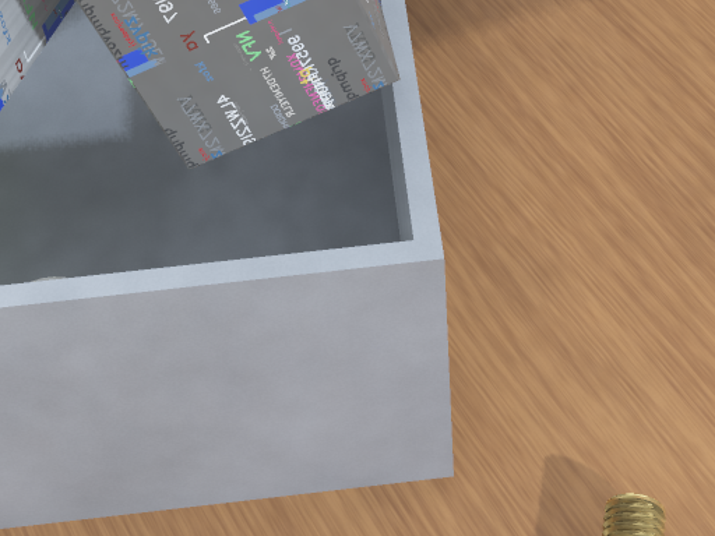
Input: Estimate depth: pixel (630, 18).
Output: 63.9cm from the camera.
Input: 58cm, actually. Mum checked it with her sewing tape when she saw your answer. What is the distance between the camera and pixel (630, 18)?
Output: The answer is 58cm.
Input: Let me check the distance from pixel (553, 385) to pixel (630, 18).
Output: I get 17.7cm.
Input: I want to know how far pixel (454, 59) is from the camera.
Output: That's 57.3cm.
